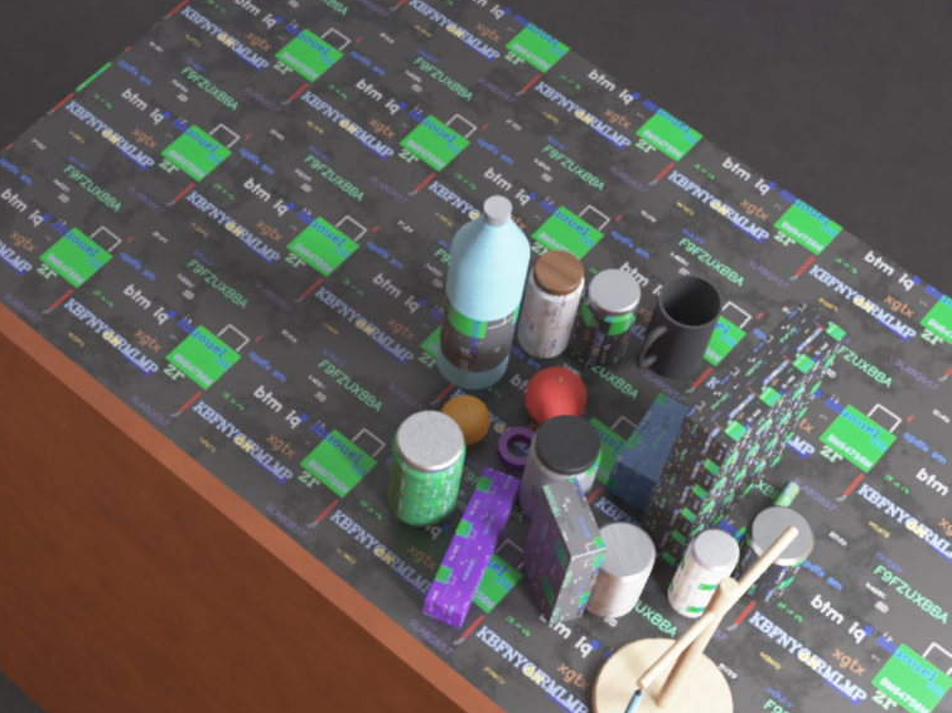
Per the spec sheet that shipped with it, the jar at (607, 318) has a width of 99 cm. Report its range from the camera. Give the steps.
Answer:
99 cm can't be right, so I'll go by the picture.
Physical span ≈ 6.5 cm
Endpoints: (581, 309), (632, 326)
Span in the image = √((632 - 581)² + (326 - 309)²) = 54 px
Focal length ≈ 1670 px
Depth = focal length · physical span / span in the image = 1670 · 6.5 / 54 = 201.0 cm
